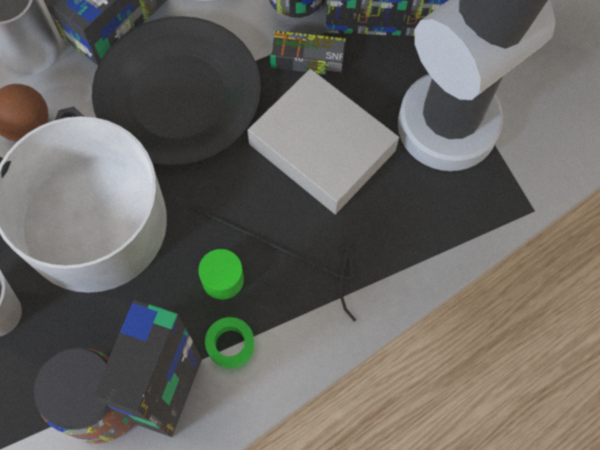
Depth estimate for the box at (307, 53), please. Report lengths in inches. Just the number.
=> 37.8
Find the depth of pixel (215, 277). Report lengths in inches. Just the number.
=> 33.5
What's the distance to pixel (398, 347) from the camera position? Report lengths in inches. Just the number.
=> 63.1
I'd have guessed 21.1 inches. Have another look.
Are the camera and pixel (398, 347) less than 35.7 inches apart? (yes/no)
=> No
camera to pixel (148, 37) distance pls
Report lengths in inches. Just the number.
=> 38.6
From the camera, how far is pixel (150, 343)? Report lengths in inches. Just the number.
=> 26.1
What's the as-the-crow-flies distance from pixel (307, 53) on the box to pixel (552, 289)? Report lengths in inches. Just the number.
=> 36.2
